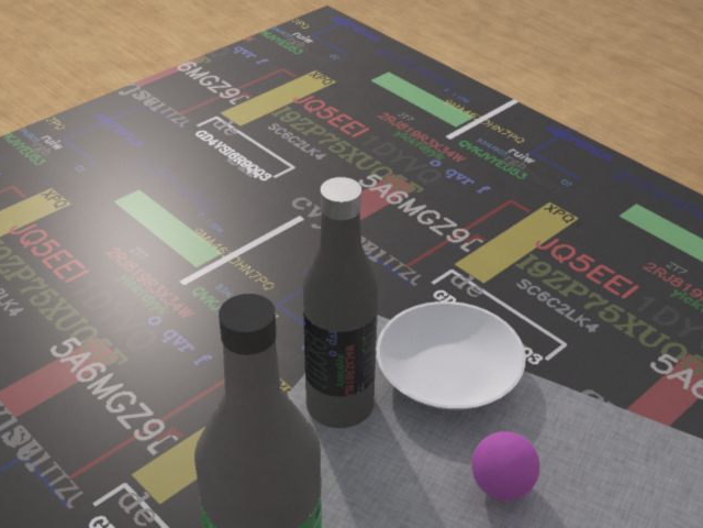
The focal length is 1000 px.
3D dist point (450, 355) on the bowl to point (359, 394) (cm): 12
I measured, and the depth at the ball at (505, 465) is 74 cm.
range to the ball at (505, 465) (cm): 74
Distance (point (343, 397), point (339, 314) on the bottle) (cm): 9.2
